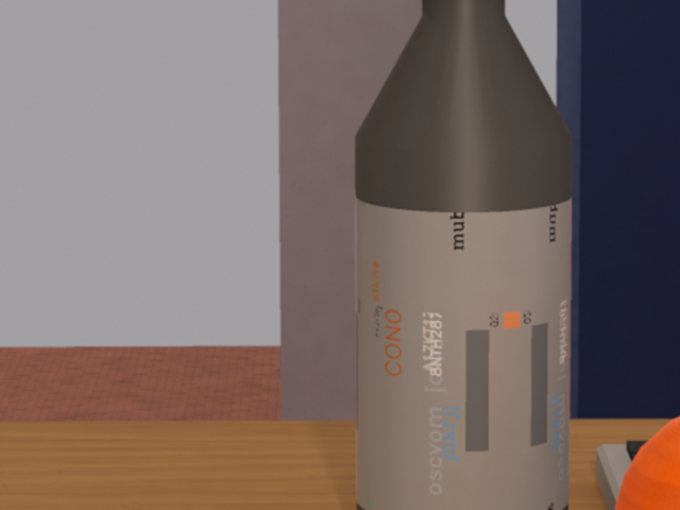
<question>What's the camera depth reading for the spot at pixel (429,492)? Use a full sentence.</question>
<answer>Along the camera's viewing axis, the spot at pixel (429,492) is 94.6 cm out.</answer>
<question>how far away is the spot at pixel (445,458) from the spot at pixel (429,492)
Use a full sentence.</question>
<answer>From the spot at pixel (429,492) to the spot at pixel (445,458) it is 1.2 cm.</answer>
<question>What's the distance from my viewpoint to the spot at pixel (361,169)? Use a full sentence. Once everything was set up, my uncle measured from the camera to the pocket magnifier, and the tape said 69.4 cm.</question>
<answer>Along the camera's viewing axis, the spot at pixel (361,169) is 95 cm out.</answer>
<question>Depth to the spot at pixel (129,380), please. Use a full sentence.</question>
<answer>The spot at pixel (129,380) has a depth from the camera of 518.8 cm.</answer>
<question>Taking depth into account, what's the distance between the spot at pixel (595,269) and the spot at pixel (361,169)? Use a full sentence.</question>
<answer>From the spot at pixel (595,269) to the spot at pixel (361,169) it is 310.1 cm.</answer>
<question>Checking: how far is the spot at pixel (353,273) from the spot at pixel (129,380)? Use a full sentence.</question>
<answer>The Euclidean distance from the spot at pixel (353,273) to the spot at pixel (129,380) measures 95.1 cm.</answer>
